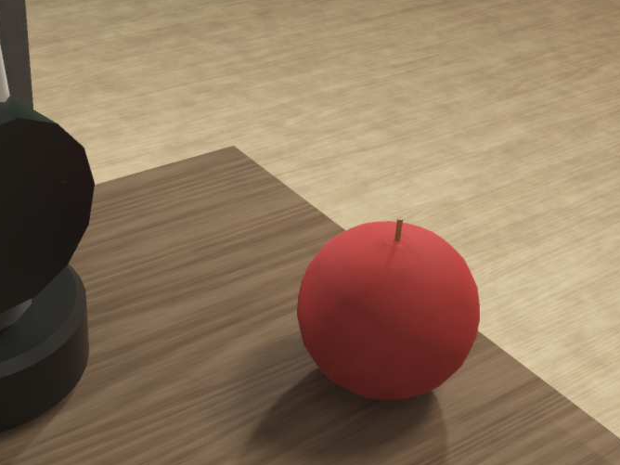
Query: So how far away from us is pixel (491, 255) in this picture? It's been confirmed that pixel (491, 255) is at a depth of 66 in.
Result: Depth: 66 in.
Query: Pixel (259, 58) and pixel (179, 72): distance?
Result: Straight line: 6.9 in.
